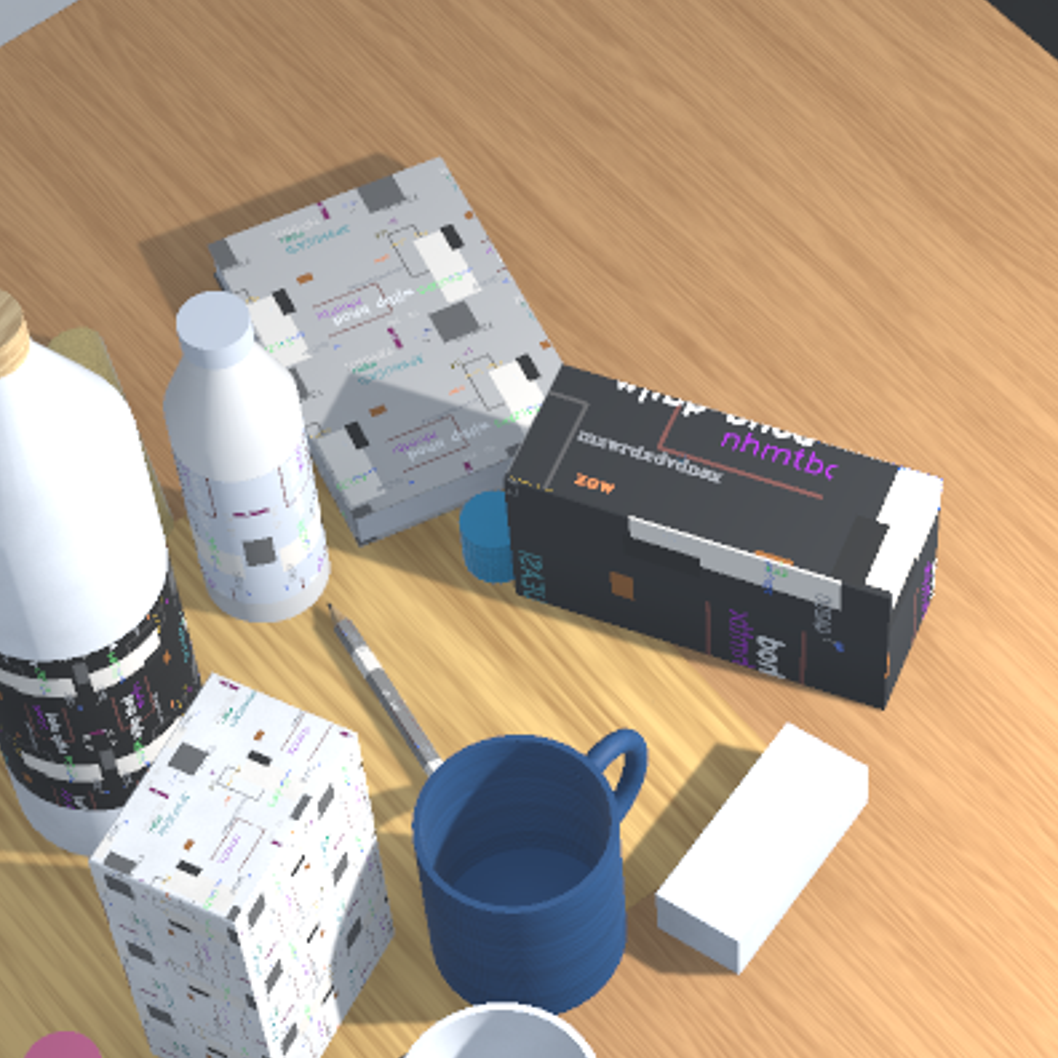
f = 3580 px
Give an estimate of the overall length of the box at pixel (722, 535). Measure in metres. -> 0.19 meters
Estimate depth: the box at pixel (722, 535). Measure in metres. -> 1.5 meters
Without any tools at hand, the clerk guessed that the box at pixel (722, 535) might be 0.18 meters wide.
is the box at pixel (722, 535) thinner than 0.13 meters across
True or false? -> True
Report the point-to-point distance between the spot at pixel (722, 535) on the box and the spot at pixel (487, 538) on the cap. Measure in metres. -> 0.13 meters
